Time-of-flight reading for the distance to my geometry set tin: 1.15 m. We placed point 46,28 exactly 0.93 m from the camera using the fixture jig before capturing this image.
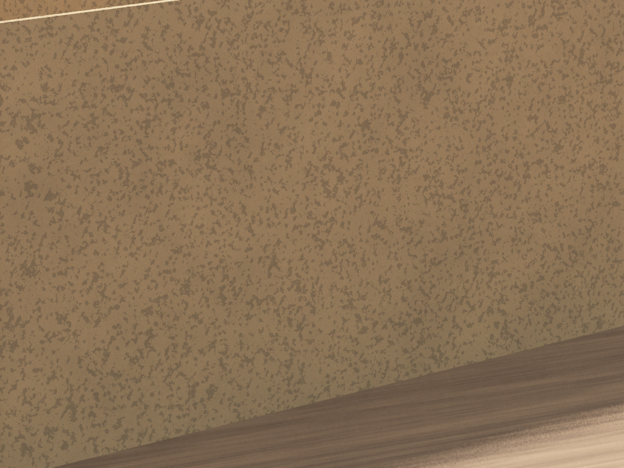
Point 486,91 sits 1.06 m from the camera.
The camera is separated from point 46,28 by 0.93 m.
